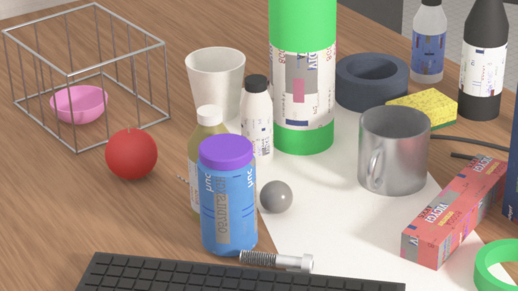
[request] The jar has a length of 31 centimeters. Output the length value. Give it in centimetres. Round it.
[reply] 31
